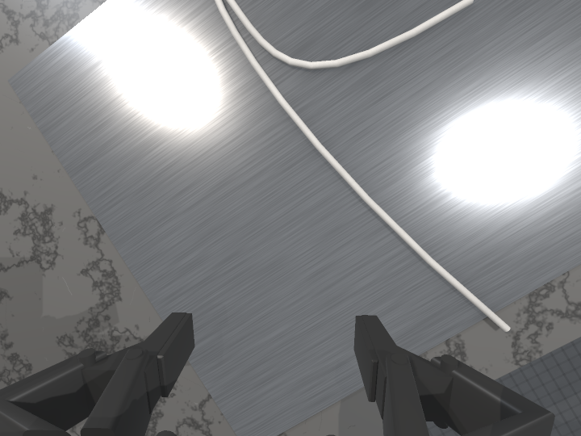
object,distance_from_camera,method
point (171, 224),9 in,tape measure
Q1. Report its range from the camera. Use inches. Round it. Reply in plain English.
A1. The depth is 9 in.

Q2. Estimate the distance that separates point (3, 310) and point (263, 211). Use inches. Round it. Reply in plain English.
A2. It comes to 10 in.

